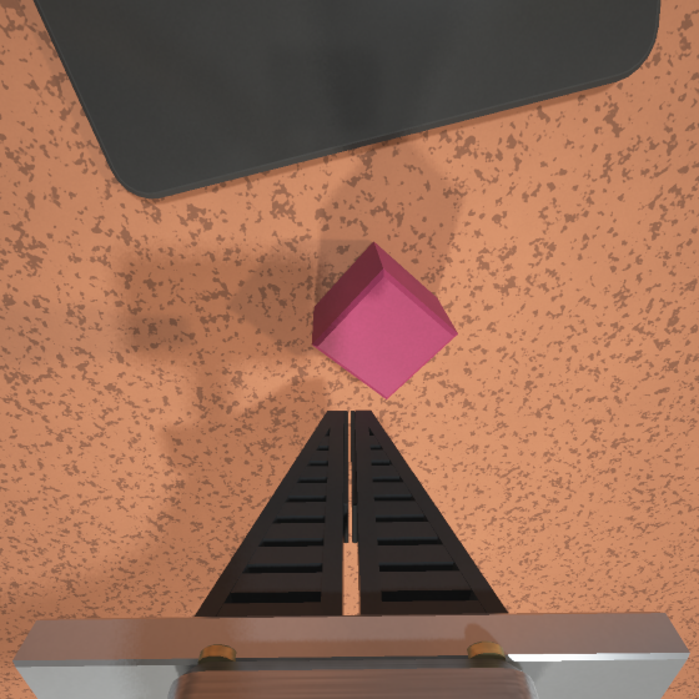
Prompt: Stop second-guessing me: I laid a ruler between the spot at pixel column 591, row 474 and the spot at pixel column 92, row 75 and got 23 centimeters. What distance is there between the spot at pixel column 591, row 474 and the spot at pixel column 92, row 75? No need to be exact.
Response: 23 centimeters

